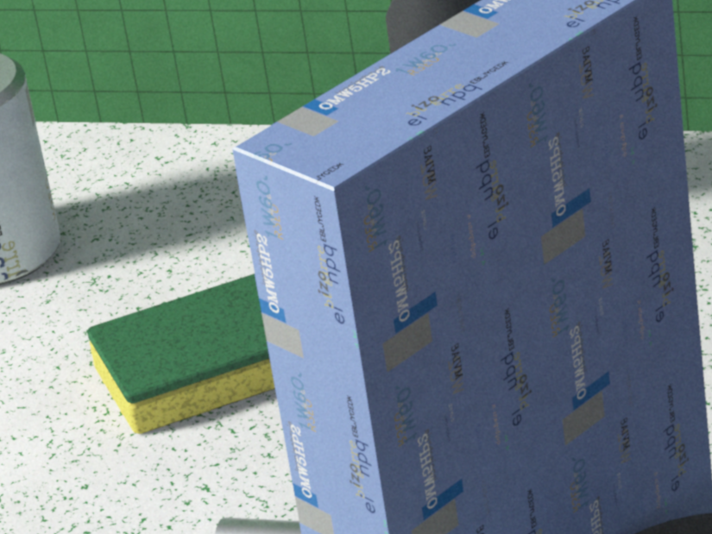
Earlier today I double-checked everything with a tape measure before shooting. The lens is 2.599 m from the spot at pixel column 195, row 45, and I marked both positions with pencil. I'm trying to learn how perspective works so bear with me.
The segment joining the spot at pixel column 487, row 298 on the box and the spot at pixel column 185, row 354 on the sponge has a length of 0.439 m.
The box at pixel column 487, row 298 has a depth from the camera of 1.445 m.
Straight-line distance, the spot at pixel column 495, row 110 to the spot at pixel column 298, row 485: 0.23 m.
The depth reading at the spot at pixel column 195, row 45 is 2.599 m.
